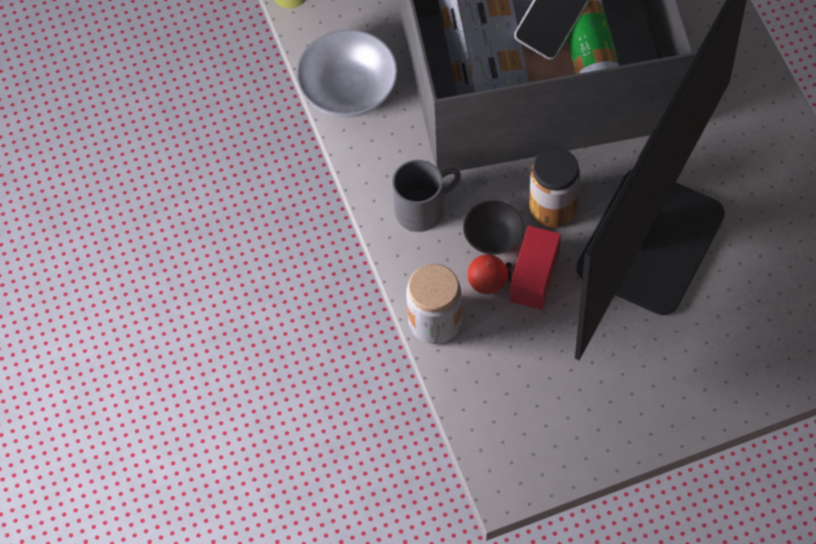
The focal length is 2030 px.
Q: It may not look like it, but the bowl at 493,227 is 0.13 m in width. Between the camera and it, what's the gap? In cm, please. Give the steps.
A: Real size = 13.0 cm (given)
Edge pixels: (463, 227), (523, 227)
Apparent size = 523 - 463 = 60 px
Distance from the camera = focal length · real size / apparent size = 2030 · 13.0 / 60 = 439.8 cm
